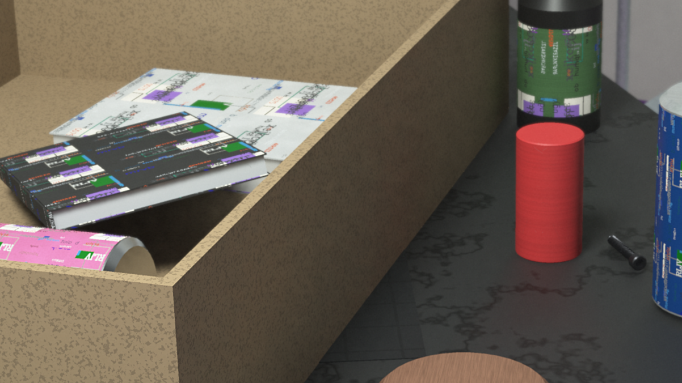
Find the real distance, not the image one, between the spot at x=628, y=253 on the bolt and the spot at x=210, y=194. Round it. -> 0.28 m.
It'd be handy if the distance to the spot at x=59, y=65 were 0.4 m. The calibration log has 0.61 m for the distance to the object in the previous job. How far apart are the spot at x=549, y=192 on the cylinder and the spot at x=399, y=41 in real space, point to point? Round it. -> 0.31 m.
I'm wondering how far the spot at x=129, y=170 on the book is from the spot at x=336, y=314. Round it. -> 0.17 m.
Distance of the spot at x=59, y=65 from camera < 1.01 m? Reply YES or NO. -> NO.
